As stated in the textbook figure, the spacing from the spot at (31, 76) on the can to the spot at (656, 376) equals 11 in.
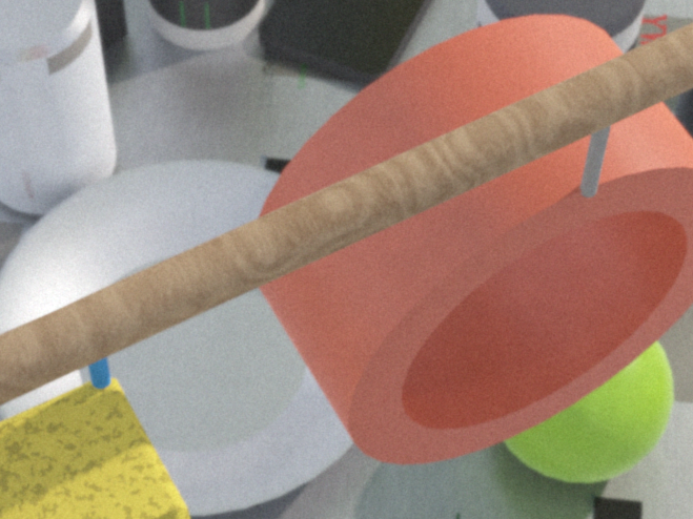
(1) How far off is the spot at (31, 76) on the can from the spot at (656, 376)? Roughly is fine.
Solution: 11 in
